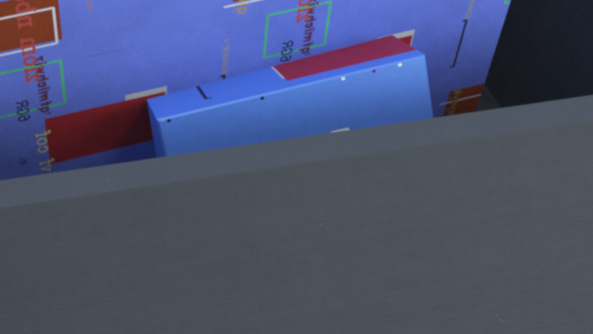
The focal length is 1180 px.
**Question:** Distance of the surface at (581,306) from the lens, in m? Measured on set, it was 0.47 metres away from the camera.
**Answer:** 0.47 metres

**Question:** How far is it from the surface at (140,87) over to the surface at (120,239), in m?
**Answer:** 0.106 metres

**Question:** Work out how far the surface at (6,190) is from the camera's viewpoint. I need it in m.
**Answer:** 0.351 metres

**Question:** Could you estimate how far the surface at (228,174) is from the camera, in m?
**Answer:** 0.365 metres

